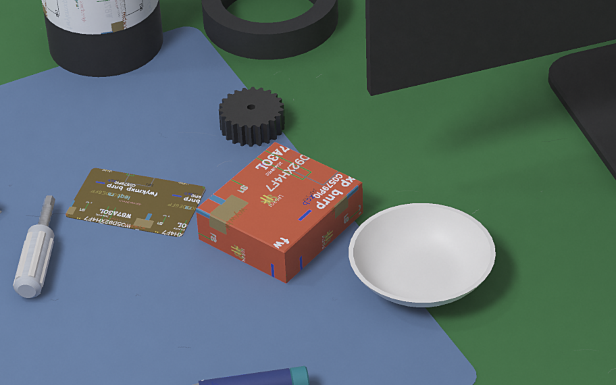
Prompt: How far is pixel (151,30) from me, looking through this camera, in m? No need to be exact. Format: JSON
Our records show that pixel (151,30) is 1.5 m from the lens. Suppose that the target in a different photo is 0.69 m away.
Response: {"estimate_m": 1.5}

